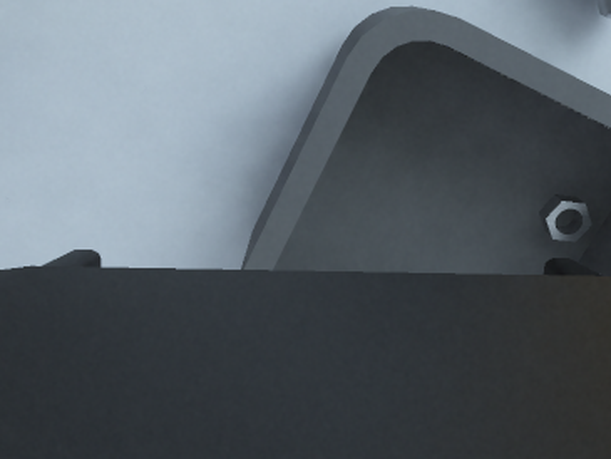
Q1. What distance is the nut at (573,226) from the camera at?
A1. 19.6 cm

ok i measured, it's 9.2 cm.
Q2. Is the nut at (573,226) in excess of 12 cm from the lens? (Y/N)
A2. N

